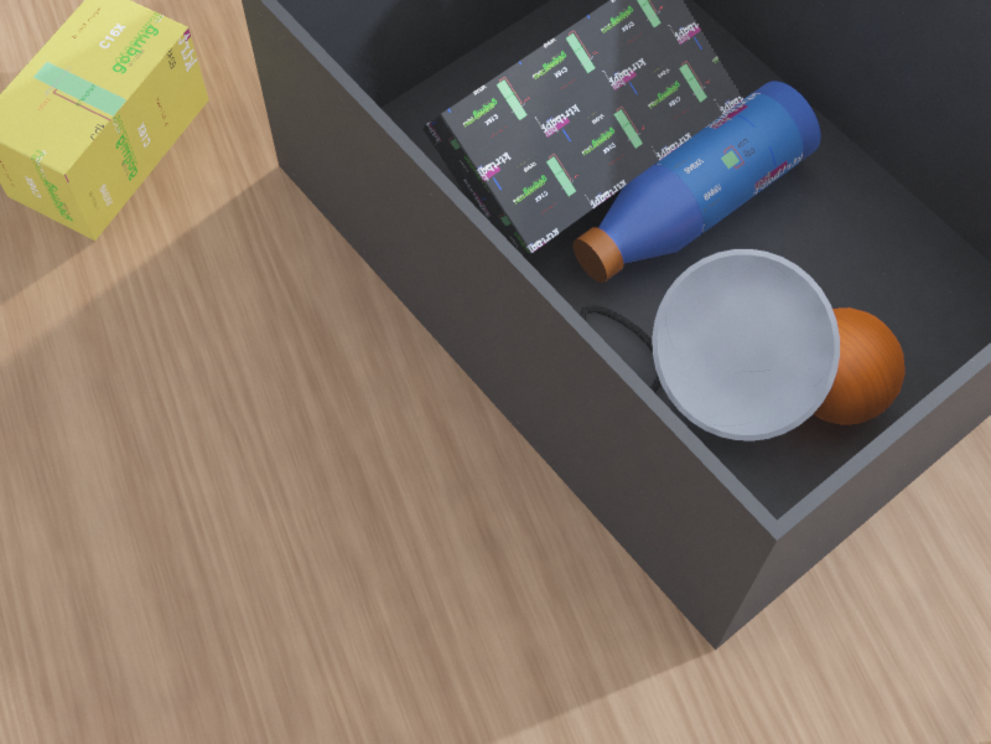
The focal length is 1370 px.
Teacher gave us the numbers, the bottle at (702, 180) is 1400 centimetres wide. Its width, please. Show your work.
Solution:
1400 centimetres can't be right, so I'll go by the picture.
Distance ≈ 80.9 cm
Opposite edges: (671, 153), (720, 220)
Size in the image = √((720 − 671)² + (220 − 153)²) = 83 px
Real size = distance × size in the image ÷ focal length = 80.9 × 83 ÷ 1370 = 4.9 cm
